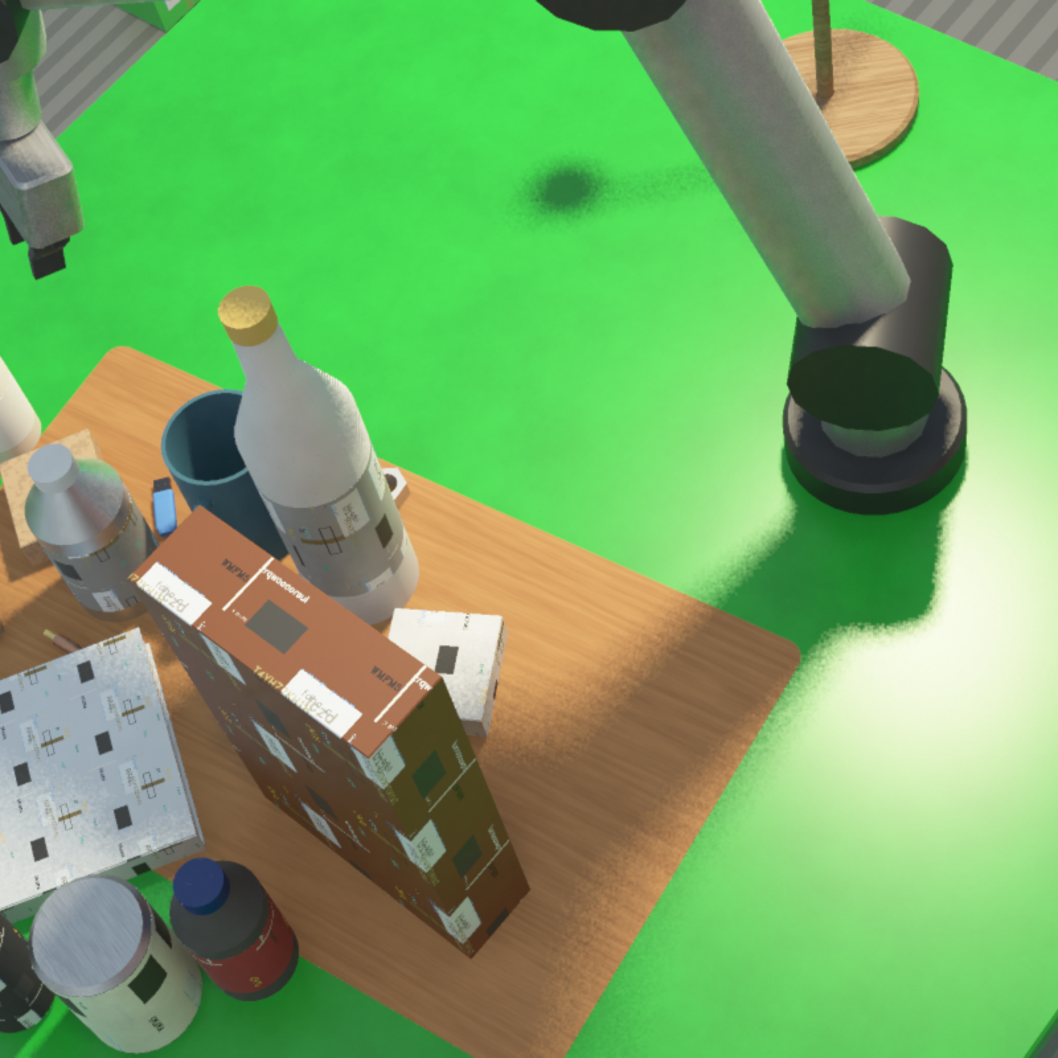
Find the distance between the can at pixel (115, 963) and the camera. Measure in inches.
The depth is 47 inches.
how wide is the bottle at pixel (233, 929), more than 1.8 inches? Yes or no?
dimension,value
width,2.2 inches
yes
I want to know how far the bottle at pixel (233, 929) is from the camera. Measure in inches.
Depth: 48.5 inches.
